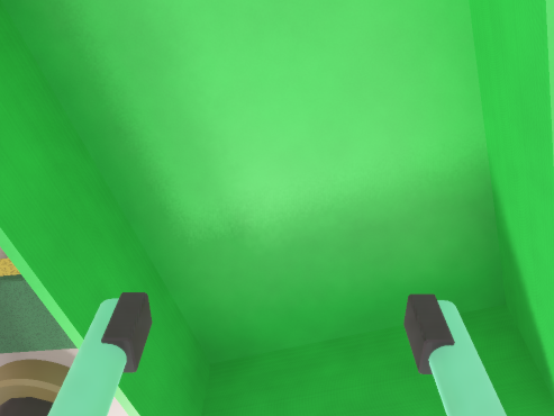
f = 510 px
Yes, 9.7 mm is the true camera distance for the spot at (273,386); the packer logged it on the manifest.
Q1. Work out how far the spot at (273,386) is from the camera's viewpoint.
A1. I think there's been a mix-up: it looks like 320 mm, not 9.7 mm.

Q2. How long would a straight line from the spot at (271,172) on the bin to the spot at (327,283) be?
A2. 84 mm

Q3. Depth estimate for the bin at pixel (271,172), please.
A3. 271 mm

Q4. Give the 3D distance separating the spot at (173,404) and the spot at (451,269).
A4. 180 mm

